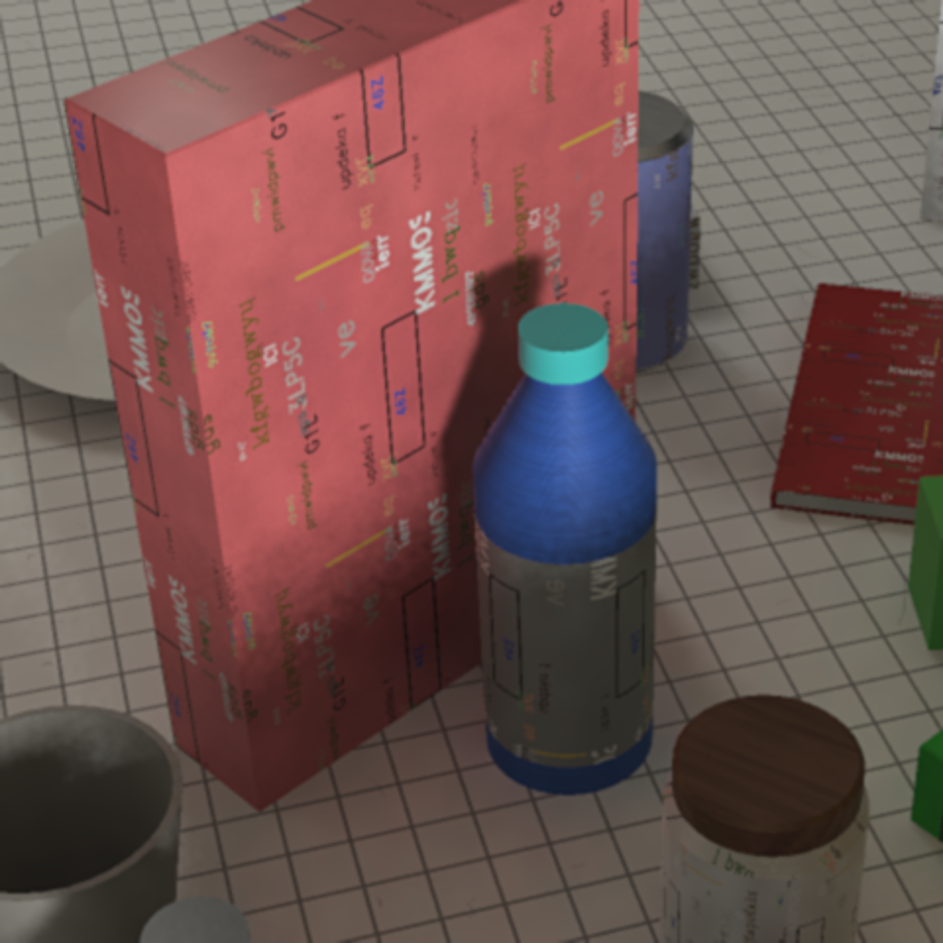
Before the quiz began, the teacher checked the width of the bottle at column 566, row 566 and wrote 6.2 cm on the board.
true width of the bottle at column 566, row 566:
6.2 cm.
